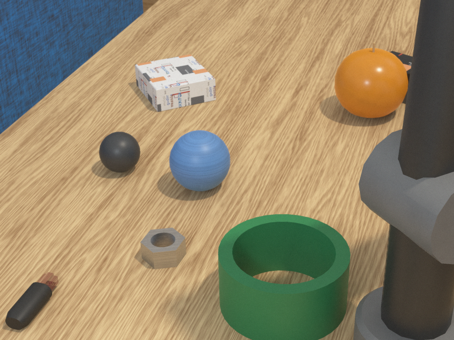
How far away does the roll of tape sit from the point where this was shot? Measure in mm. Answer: About 545 mm.
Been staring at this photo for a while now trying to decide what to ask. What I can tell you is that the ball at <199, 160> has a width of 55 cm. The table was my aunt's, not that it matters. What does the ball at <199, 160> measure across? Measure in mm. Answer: I think there's been a mix-up: it looks like 55 mm, not 55 cm.
